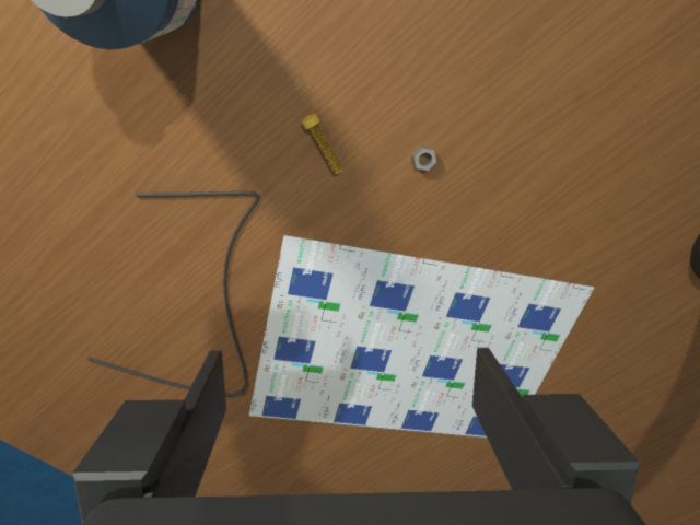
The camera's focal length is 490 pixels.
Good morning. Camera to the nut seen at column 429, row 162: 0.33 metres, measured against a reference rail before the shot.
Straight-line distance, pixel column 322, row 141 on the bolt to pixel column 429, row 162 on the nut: 0.07 metres.
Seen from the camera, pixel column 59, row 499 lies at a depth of 1.56 metres.
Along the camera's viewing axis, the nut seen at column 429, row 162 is 0.33 metres out.
